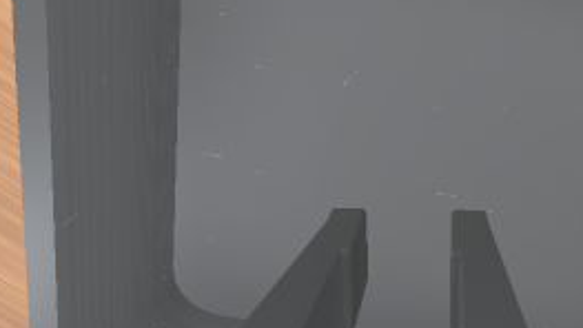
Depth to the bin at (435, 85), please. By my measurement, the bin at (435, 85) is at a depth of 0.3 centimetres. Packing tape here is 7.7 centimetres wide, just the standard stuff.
That 0.3 centimetres doesn't fit this picture. I'd estimate 15.7 centimetres.
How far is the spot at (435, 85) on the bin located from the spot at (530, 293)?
~8.5 centimetres
